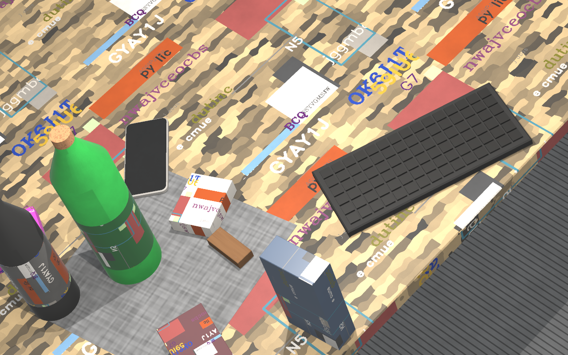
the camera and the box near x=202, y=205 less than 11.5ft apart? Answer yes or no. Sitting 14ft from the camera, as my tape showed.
no
